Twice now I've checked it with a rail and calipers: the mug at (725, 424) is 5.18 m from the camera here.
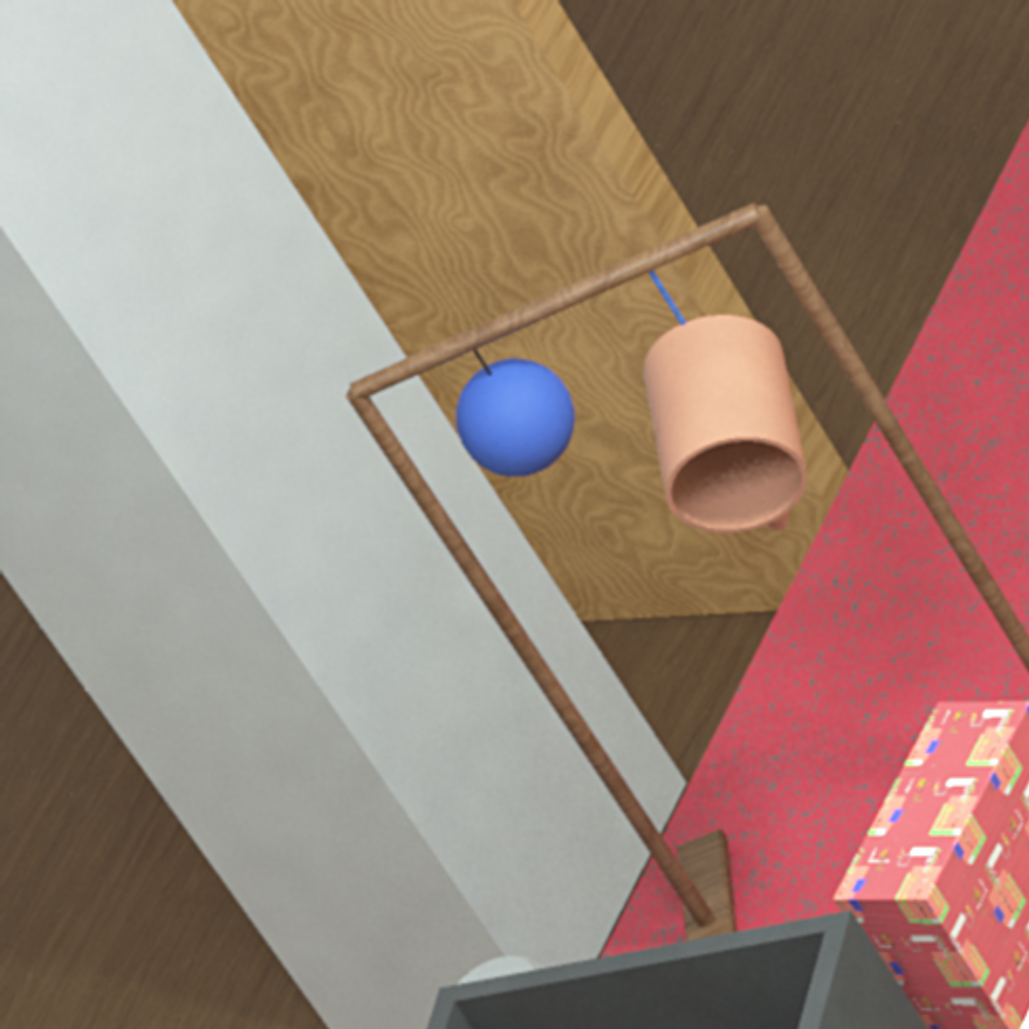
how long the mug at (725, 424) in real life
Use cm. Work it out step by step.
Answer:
Distance ≈ 518.0 cm (as stated)
Edges: (705, 317), (744, 530)
Size in pixels = sqrt((744 - 705)^2 + (530 - 317)^2) = 217 px
Focal length ≈ 7910 px
True size = distance * size in pixels / focal length = 518.0 * 217 / 7910 = 14.2 cm
